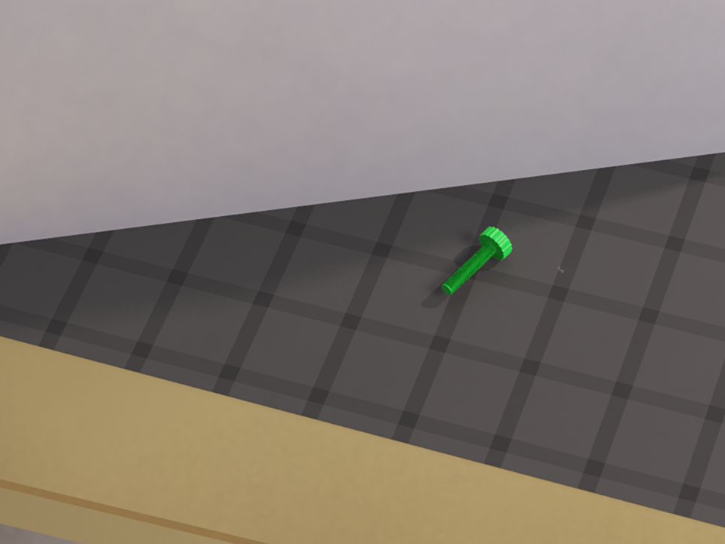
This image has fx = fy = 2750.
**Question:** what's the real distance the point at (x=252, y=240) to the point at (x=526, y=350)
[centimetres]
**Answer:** 11.1

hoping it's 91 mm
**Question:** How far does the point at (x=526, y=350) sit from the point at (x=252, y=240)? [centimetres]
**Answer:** 11.1

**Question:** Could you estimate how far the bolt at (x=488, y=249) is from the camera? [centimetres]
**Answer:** 98.4

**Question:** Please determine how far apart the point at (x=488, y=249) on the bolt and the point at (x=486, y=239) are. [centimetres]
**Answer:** 0.4

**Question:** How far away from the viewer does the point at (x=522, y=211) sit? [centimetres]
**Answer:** 100.3

